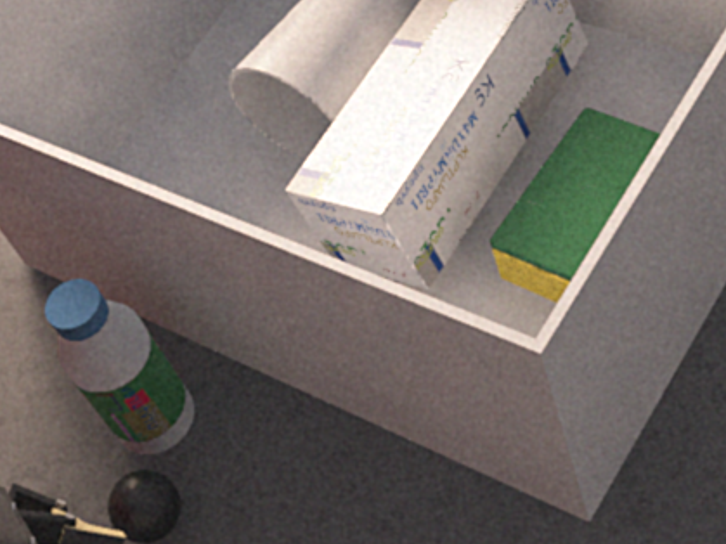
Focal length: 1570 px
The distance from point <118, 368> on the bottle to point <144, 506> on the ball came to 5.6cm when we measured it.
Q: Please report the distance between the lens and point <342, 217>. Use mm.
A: 643 millimeters
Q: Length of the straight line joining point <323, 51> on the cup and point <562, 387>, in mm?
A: 225 millimeters
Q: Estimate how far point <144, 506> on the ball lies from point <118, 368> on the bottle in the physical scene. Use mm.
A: 56 millimeters
